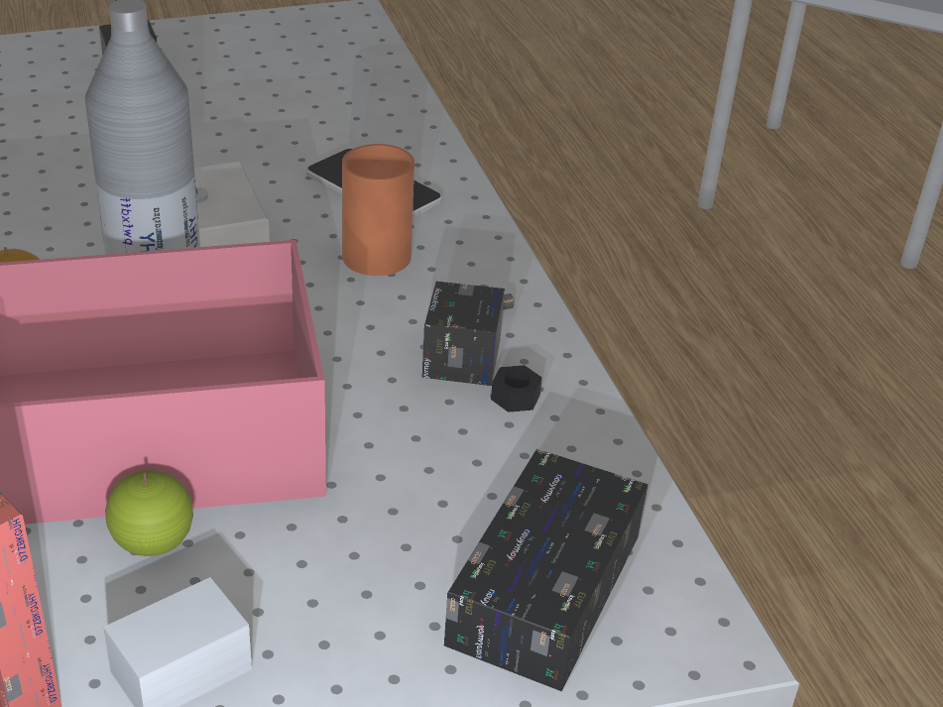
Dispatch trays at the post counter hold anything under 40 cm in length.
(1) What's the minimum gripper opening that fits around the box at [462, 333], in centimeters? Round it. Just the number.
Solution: 7
